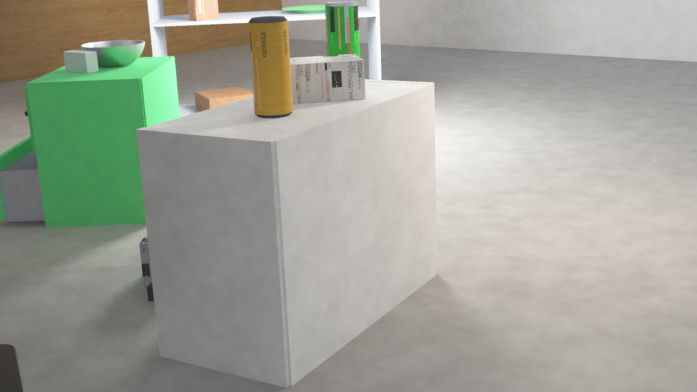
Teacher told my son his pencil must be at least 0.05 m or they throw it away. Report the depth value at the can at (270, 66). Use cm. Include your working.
True span ≈ 5.2 cm
Edges: (251, 68), (290, 66)
Span in pixels = √((290 − 251)² + (68 − 66)²) = 39 px
Focal length ≈ 930 px
Depth = focal length × true span ÷ span in pixels = 930 × 5.2 ÷ 39 = 124.0 cm
